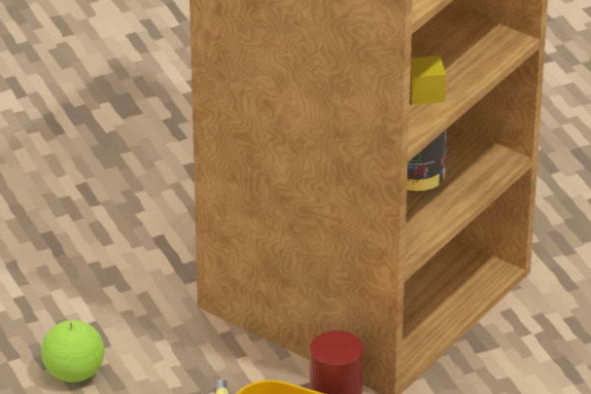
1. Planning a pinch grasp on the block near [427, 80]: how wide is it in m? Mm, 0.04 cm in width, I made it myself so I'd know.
About 0.04 meters, going by the photo. Is 0.04 cm a typo?
